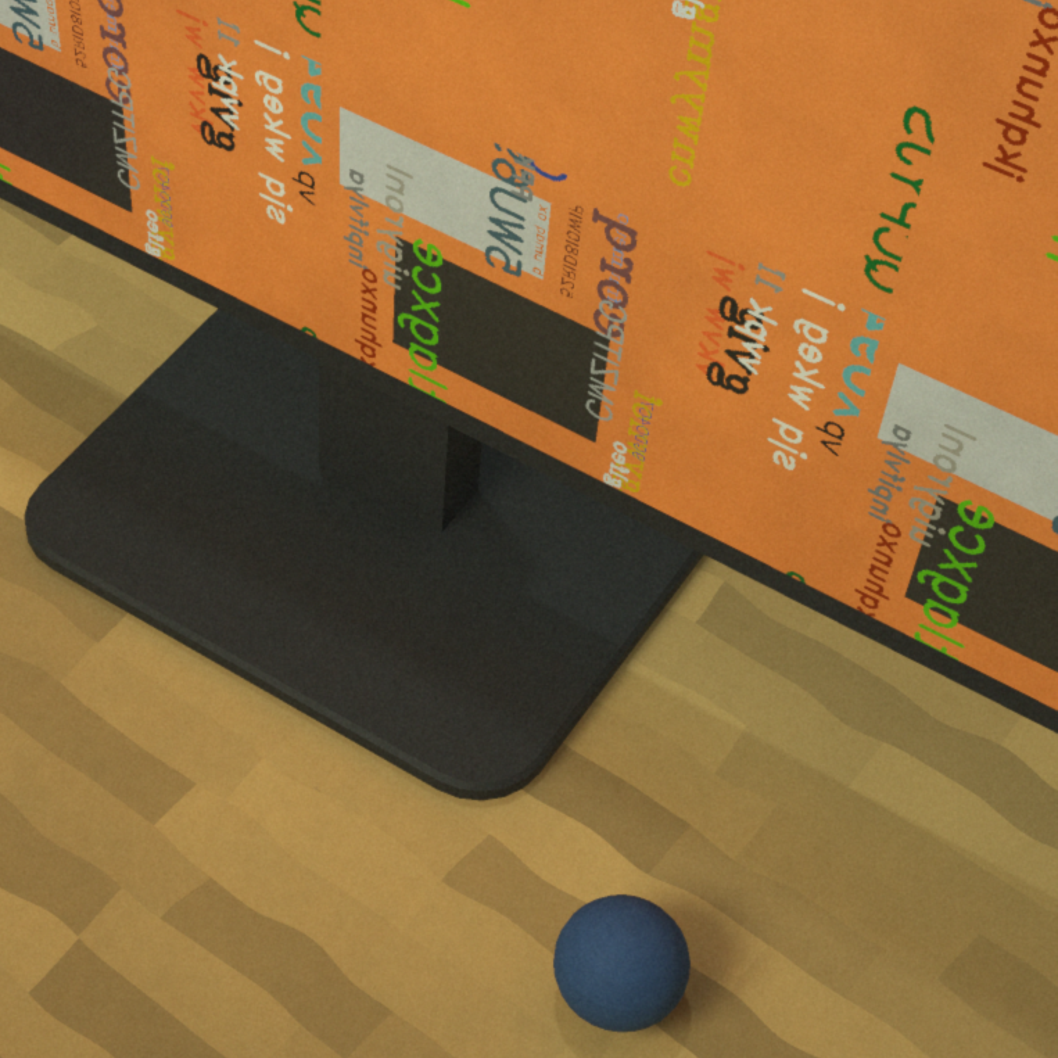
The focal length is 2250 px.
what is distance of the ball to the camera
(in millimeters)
Roughly 686 millimeters

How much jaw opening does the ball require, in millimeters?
Roughly 42 millimeters

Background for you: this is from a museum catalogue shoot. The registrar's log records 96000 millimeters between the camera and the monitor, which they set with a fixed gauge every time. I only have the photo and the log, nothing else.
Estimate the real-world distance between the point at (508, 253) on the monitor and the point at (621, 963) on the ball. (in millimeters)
Roughly 220 millimeters

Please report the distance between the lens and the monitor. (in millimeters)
I think there's been a mix-up: it looks like 688 millimeters, not 96000 millimeters.

